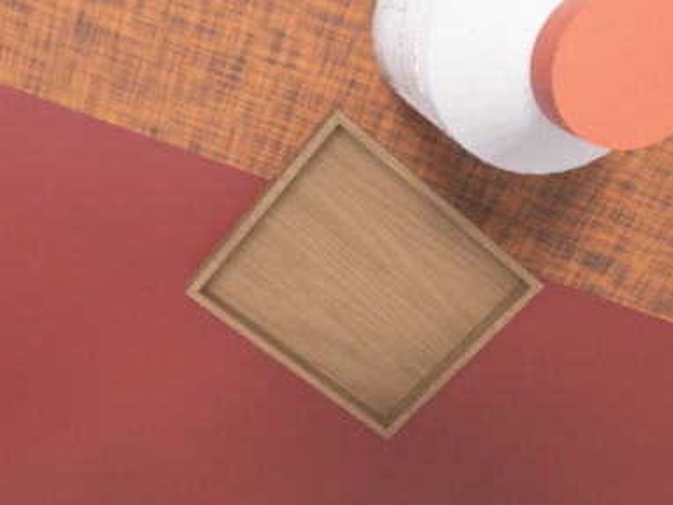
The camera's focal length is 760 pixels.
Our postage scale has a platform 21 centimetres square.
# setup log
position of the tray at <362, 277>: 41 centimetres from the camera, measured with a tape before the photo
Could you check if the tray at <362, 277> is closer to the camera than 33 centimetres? No
